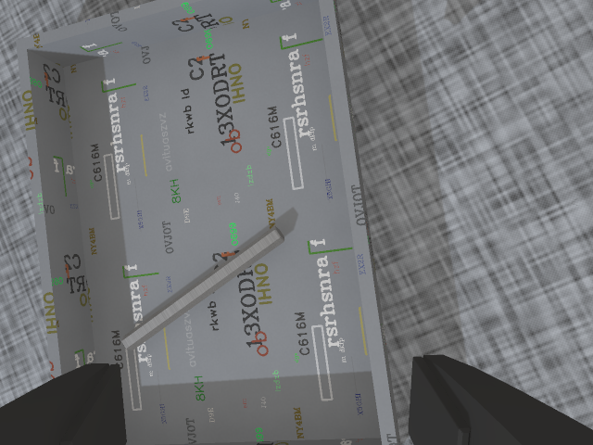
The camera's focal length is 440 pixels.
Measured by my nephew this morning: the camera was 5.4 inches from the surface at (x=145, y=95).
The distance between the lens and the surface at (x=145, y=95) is 5.4 inches.
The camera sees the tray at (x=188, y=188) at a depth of 5.3 inches.
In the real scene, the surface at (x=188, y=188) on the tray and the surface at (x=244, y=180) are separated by 0.7 inches, point to point.
